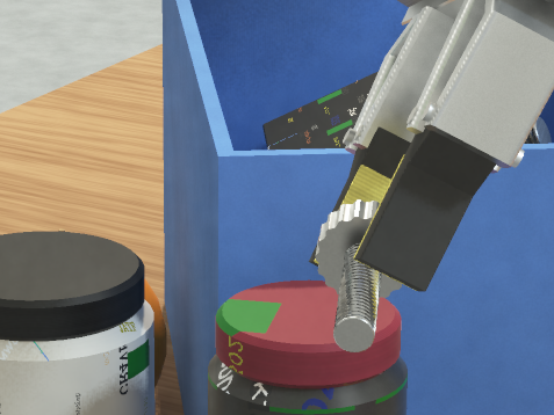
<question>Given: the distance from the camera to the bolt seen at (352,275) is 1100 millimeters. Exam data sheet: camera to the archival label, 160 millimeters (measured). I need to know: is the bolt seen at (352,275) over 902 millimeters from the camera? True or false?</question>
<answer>true</answer>
